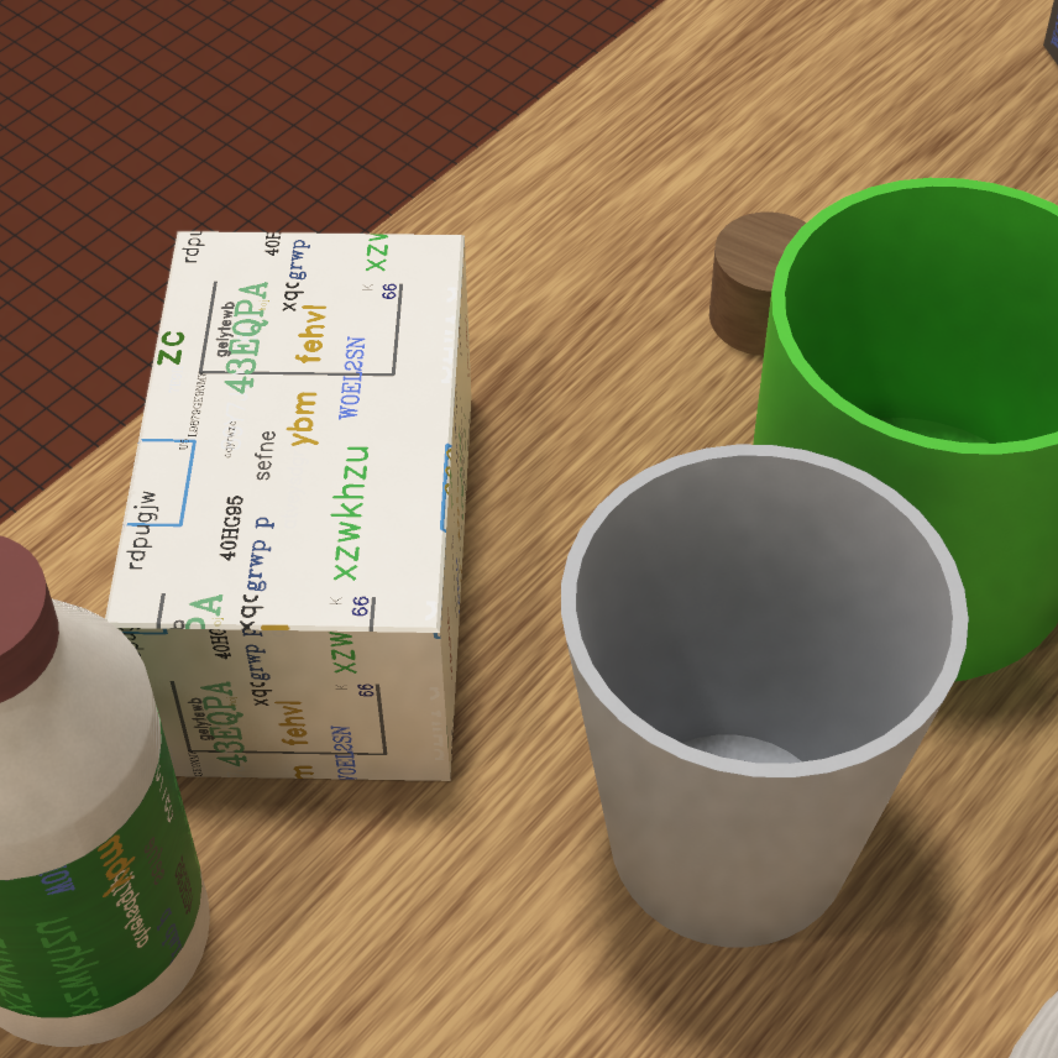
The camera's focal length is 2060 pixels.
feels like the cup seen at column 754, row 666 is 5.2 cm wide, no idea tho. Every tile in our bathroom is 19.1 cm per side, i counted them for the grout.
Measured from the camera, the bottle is 37.9 cm away.
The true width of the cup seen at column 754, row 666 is 7.6 cm.
